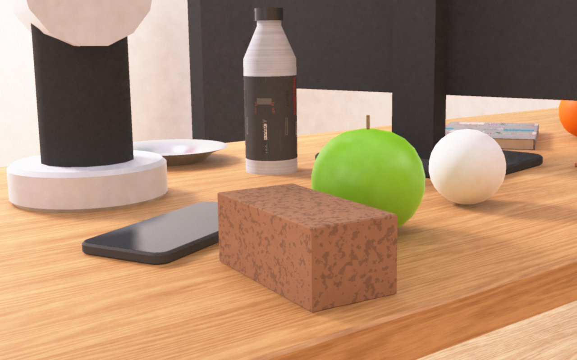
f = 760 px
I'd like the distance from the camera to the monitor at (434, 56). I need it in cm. 81.9 centimetres.
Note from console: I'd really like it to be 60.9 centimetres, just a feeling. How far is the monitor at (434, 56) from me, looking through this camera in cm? 81.9 centimetres.
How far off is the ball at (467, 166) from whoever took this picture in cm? 62.4 centimetres.
